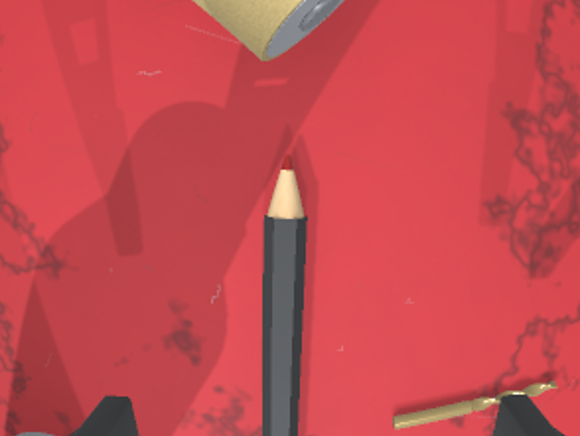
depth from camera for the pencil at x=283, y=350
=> 106 mm
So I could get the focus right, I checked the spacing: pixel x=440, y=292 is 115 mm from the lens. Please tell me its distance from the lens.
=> 115 mm
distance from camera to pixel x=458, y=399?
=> 120 mm
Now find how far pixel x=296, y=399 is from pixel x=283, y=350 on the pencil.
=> 18 mm
